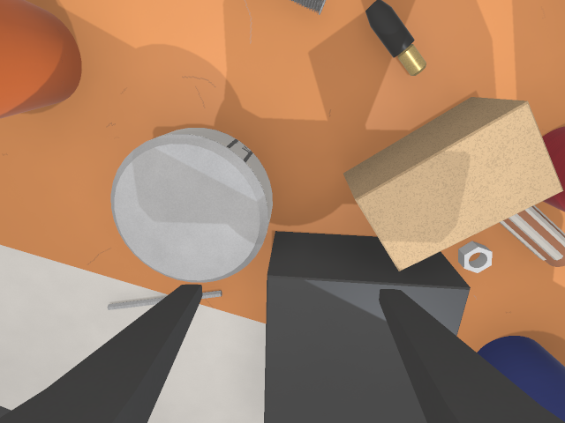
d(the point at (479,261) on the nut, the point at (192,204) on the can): 17.7 centimeters
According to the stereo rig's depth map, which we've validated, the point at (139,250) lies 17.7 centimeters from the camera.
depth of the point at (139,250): 17.7 centimeters
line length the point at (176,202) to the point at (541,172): 16.3 centimeters
